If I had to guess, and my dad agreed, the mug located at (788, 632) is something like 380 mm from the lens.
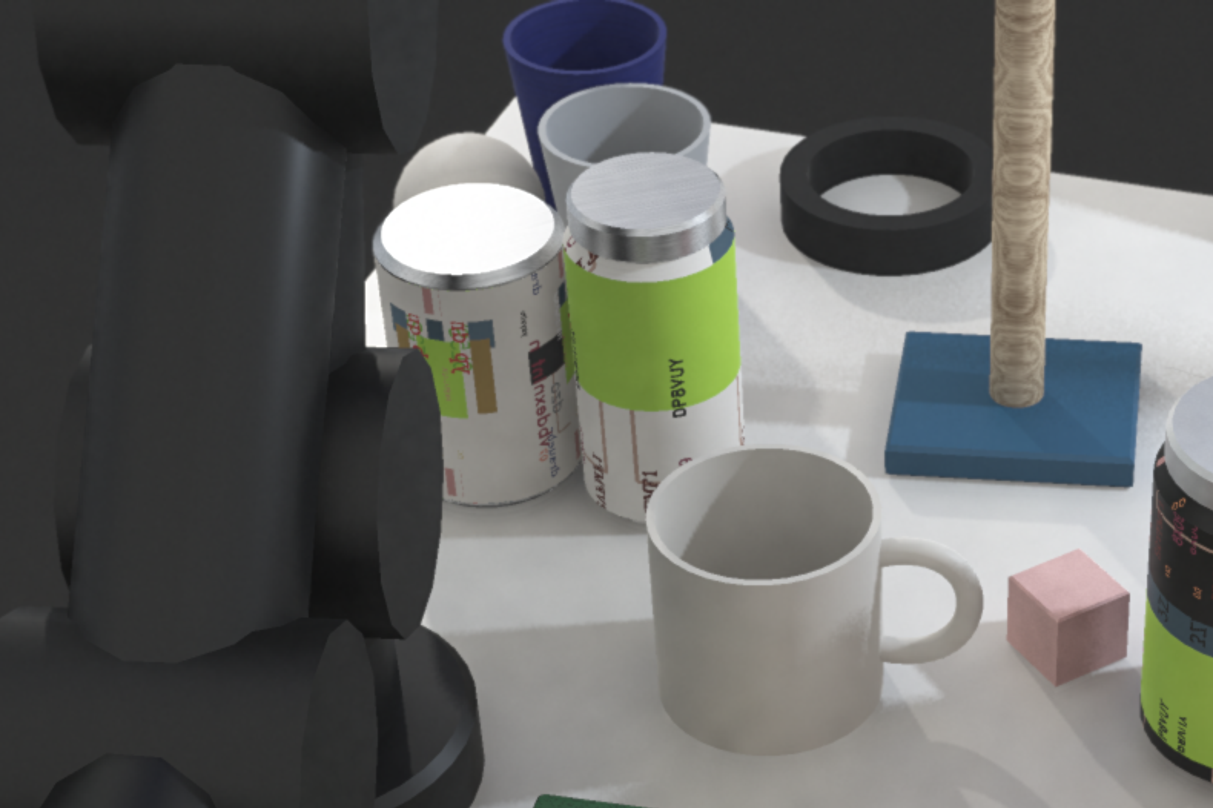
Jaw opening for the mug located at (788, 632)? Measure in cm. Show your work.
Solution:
Depth ≈ 104.4 cm
Endpoints: (654, 608), (978, 583)
Size in the image = √((978 − 654)² + (608 − 583)²) = 325 px
Focal length ≈ 2940 px
Actual size = depth × size in the image / focal length = 104.4 × 325 / 2940 = 11.5 cm
